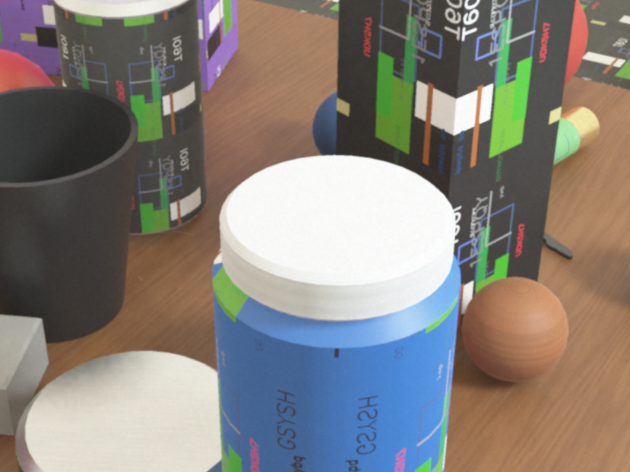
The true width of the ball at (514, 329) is 4 cm.
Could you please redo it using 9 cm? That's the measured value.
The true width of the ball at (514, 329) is 9 cm.
